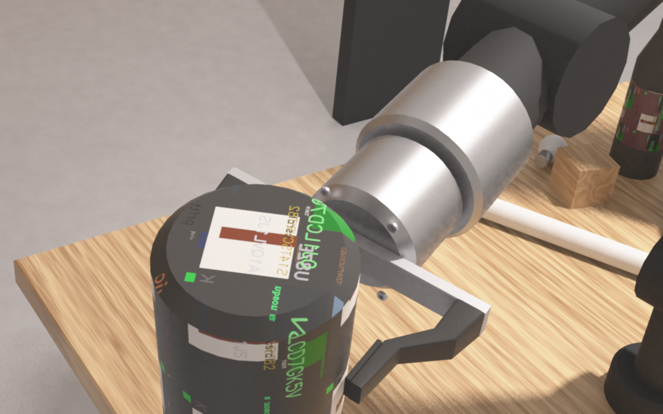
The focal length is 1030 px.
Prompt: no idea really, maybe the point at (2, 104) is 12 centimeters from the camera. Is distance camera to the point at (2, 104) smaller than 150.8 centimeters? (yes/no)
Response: No.

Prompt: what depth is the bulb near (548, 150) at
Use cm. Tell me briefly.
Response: 120.8 centimeters, roughly.

